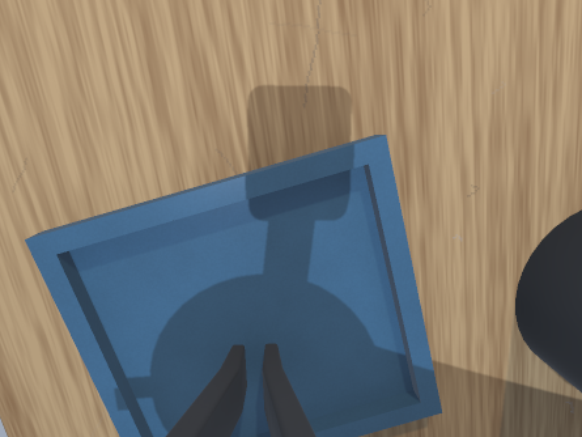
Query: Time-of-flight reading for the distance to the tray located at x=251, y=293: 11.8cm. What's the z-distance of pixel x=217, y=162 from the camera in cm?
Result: 11.2cm
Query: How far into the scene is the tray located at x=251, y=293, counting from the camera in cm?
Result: 11.8cm
